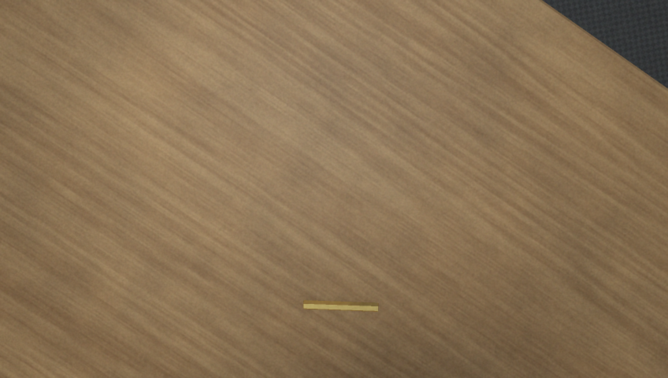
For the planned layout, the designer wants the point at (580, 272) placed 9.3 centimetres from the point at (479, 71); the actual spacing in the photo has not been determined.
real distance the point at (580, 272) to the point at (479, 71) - 10.3 centimetres
